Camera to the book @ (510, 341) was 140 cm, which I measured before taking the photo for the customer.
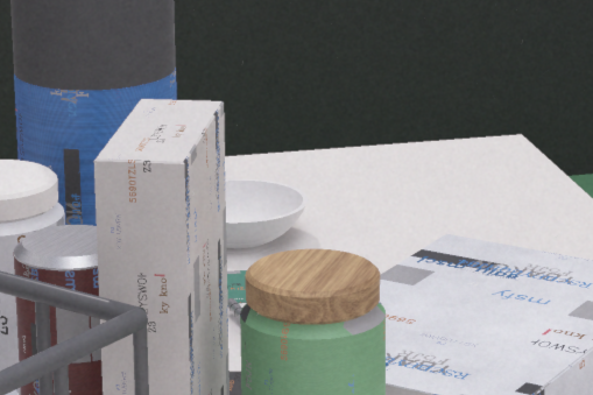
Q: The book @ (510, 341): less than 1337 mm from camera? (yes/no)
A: No
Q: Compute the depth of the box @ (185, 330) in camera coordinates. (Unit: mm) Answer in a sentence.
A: It's 1128 mm away.
